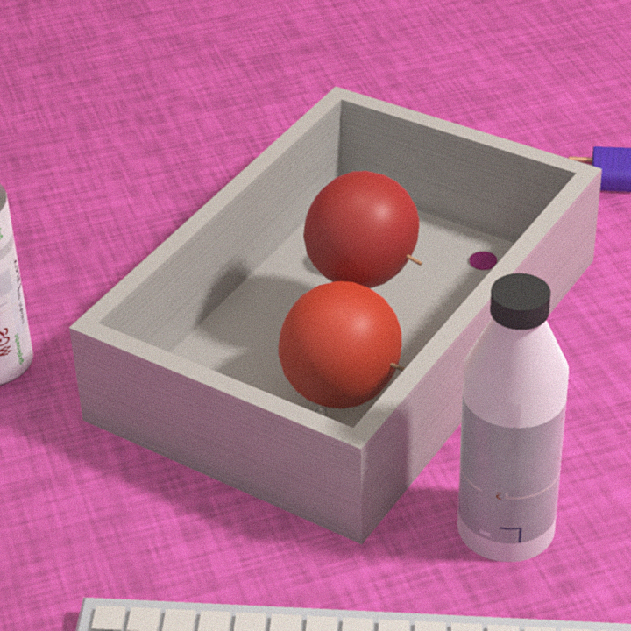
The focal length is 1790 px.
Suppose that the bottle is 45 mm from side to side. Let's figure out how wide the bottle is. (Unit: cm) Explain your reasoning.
Real span = 4.5 cm, as given
There's nothing to calculate: the width is 4.5 cm.
